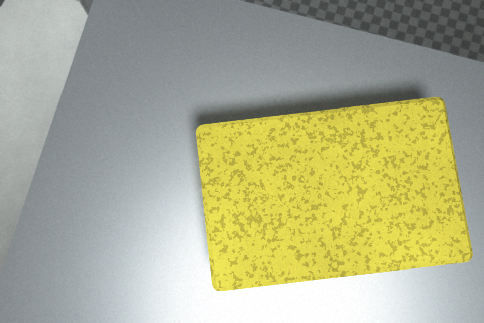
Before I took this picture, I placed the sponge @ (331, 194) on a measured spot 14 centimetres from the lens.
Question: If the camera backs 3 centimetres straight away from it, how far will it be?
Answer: 17 centimetres

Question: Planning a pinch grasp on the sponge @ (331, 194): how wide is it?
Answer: 5.3 centimetres

